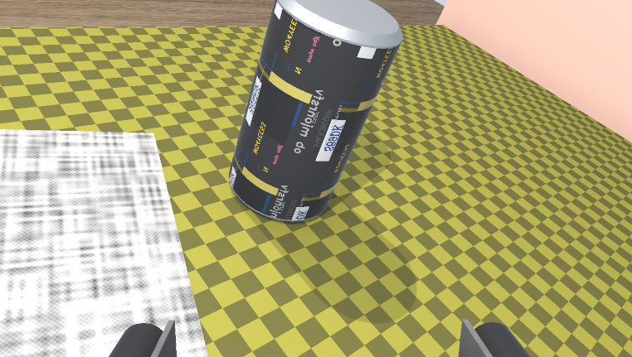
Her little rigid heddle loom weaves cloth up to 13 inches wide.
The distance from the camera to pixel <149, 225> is 10 inches.
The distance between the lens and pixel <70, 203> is 9 inches.
